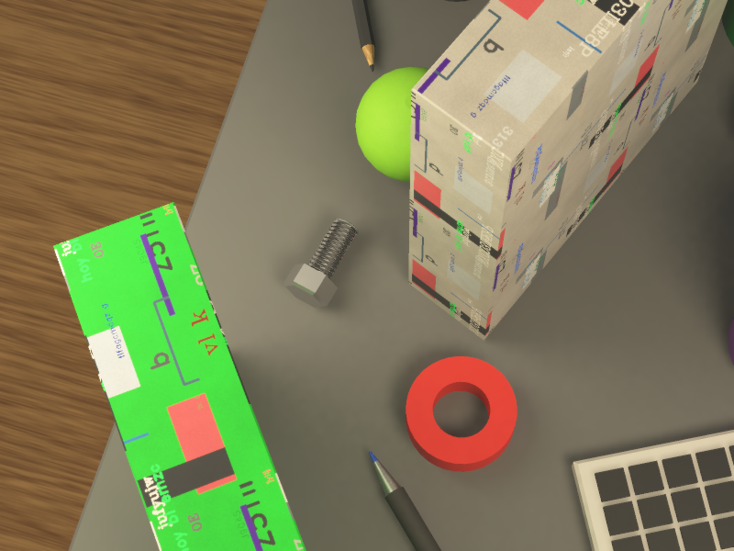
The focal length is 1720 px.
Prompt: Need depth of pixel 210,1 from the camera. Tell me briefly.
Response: 73 inches from the camera.

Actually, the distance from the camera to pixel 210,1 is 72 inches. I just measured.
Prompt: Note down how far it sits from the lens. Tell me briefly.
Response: It's 72 inches away.

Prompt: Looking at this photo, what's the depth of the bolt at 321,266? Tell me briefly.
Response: 38 inches.

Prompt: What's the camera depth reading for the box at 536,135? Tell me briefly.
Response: The depth is 29.1 inches.

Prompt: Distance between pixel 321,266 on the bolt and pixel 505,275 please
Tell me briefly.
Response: Straight line: 4.8 inches.

